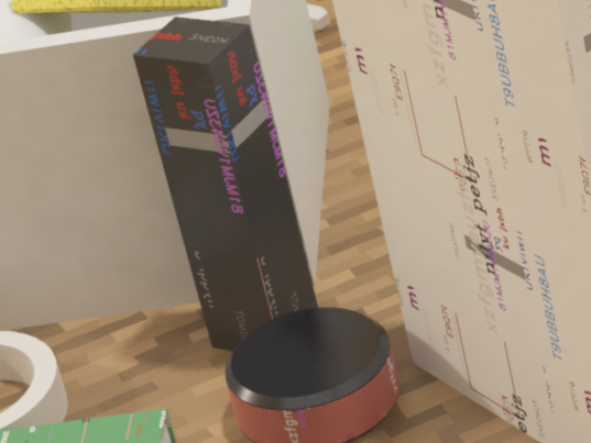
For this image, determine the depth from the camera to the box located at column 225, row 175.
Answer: About 133 centimeters.
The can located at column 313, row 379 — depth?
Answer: About 131 centimeters.
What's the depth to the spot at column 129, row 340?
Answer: About 144 centimeters.
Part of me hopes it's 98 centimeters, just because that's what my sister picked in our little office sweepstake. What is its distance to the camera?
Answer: About 144 centimeters.
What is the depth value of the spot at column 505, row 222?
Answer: About 121 centimeters.
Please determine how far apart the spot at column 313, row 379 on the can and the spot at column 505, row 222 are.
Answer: About 15 centimeters.
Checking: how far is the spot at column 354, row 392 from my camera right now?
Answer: About 130 centimeters.
